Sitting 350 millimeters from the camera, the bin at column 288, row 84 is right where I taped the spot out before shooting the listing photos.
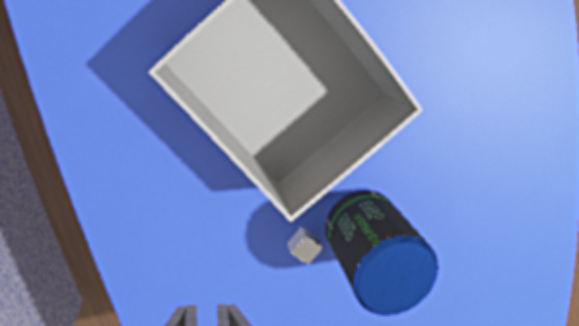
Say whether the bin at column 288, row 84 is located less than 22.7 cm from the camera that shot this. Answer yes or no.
no
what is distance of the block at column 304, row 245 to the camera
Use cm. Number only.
37.3
